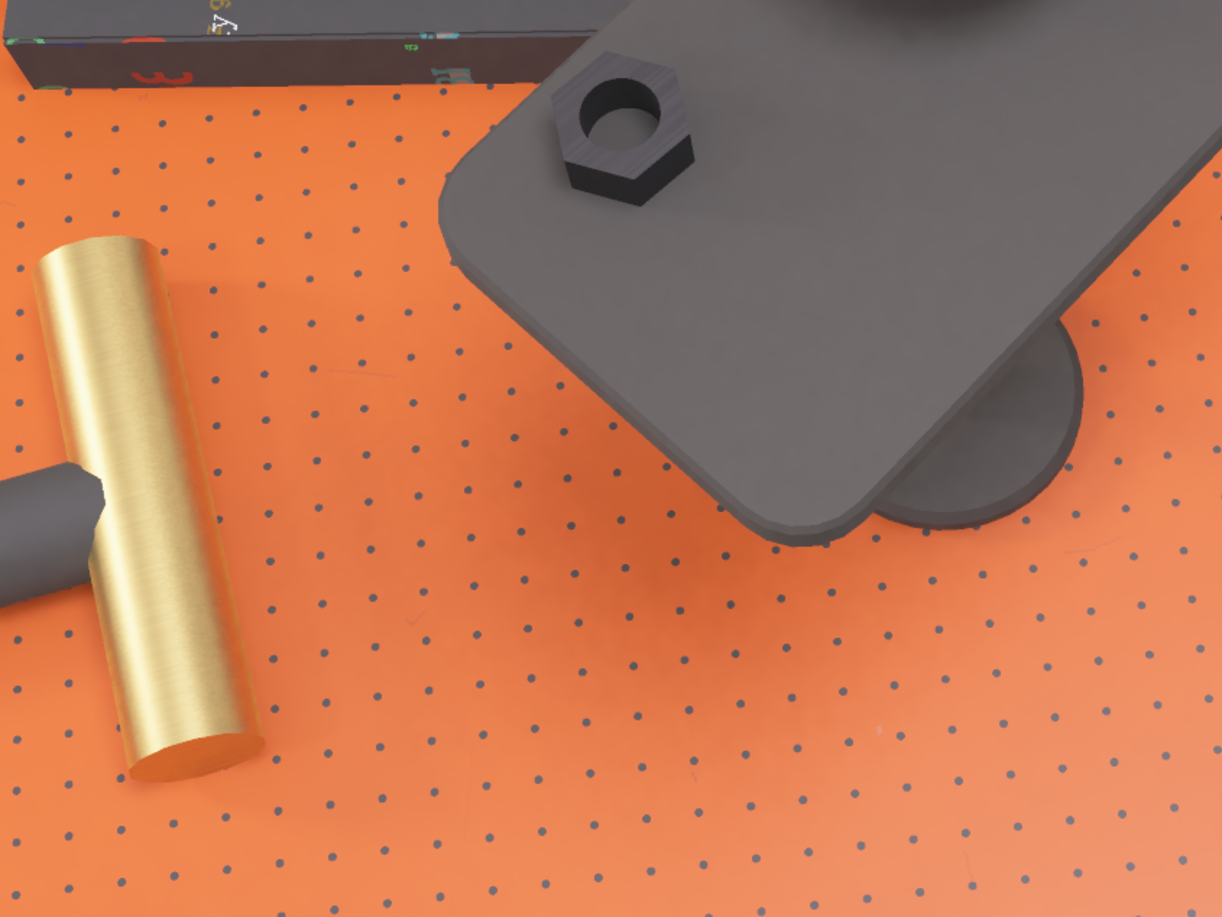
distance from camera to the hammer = 0.537 metres
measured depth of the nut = 0.413 metres
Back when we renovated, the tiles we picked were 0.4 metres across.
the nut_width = 0.019 metres
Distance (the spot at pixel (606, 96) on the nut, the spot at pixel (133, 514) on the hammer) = 0.18 metres
